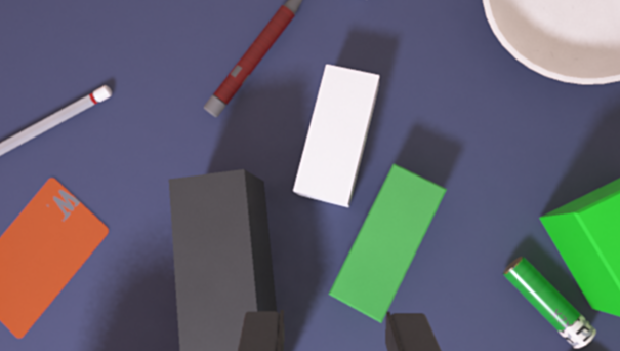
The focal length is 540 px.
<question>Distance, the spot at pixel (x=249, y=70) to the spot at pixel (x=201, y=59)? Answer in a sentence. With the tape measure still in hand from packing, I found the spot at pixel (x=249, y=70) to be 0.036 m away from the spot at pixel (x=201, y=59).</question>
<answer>A string stretched from the spot at pixel (x=249, y=70) to the spot at pixel (x=201, y=59) would measure 0.036 m.</answer>
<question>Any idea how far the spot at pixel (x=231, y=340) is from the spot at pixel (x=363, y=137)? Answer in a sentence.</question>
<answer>The segment joining the spot at pixel (x=231, y=340) and the spot at pixel (x=363, y=137) has a length of 0.125 m.</answer>
